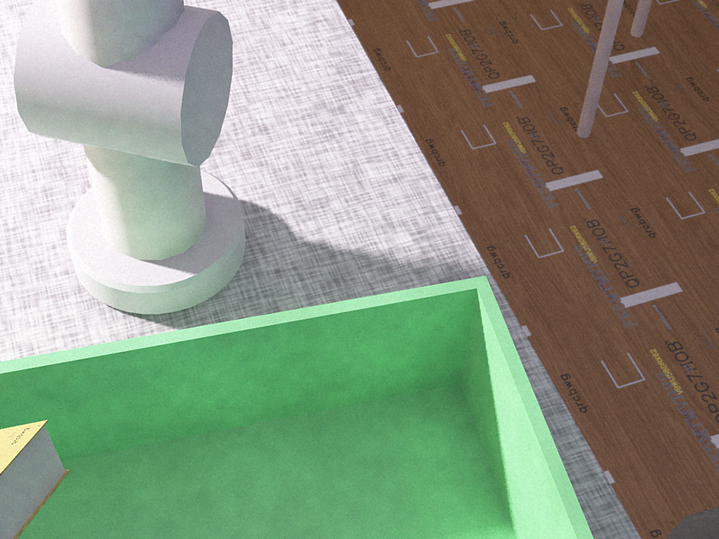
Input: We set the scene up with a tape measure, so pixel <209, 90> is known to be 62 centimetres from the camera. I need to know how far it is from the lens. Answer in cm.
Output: 62 centimetres.
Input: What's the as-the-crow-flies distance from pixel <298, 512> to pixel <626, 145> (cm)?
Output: 136.8 centimetres.
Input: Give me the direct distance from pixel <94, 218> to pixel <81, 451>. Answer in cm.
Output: 16.7 centimetres.
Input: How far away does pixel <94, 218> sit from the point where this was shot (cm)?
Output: 72.1 centimetres.
